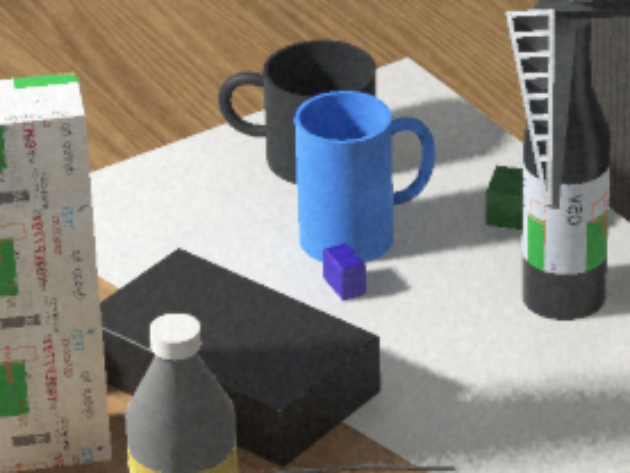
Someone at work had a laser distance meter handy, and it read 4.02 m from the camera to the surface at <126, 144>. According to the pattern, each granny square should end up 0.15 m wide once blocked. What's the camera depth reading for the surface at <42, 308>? 2.19 m
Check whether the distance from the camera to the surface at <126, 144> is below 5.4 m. yep
